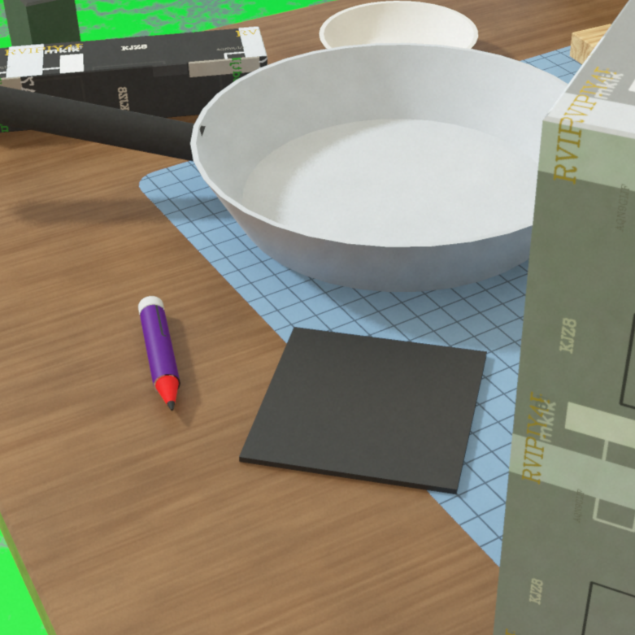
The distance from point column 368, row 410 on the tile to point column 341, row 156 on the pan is 0.24 m.
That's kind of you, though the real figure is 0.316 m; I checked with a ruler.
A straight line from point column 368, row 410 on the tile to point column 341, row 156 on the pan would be 0.316 m long.
